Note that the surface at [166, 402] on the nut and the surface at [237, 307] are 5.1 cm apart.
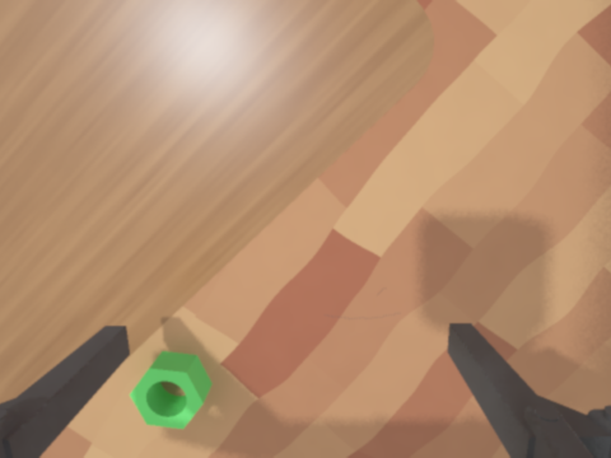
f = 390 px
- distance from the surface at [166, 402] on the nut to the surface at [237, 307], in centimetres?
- 5.1 cm
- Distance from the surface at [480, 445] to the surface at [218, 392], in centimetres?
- 11.8 cm
